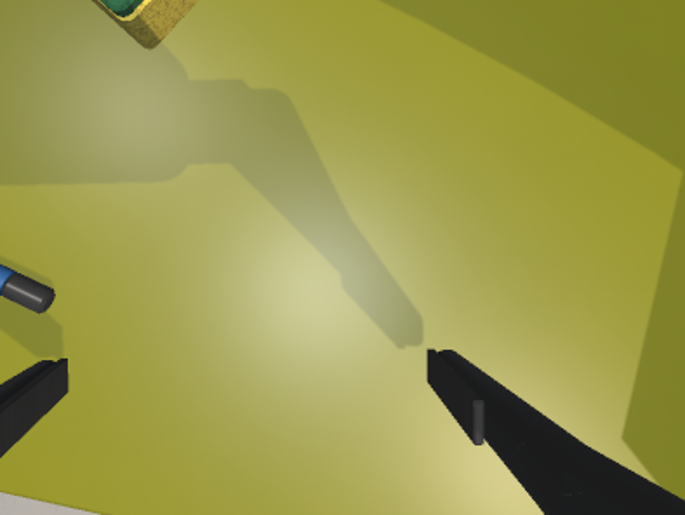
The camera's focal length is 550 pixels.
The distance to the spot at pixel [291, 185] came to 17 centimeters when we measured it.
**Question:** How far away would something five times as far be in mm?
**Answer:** 850 mm

